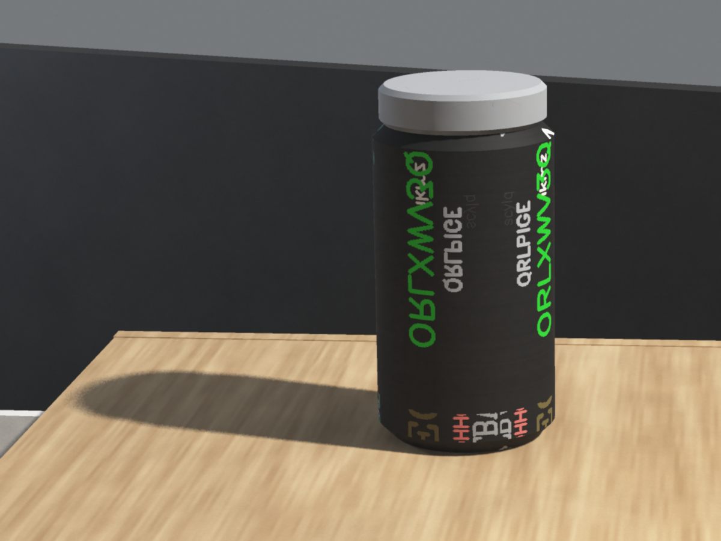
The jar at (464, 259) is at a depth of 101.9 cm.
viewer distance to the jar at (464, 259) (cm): 101.9
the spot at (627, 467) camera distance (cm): 102.2
